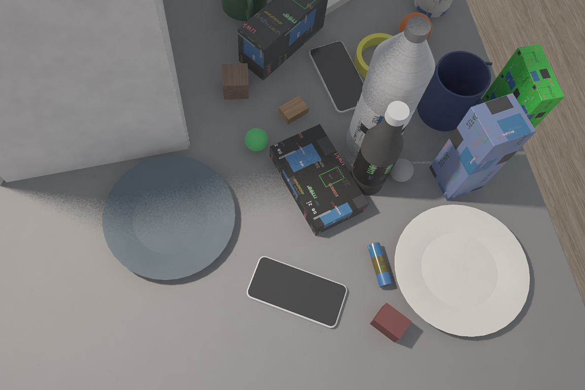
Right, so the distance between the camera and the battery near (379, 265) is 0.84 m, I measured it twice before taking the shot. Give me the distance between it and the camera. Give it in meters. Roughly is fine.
0.84 m
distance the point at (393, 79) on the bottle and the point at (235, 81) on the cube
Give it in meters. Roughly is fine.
Around 0.3 m
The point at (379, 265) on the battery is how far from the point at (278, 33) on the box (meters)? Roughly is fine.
Around 0.4 m
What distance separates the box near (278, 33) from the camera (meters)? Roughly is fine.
Around 0.91 m
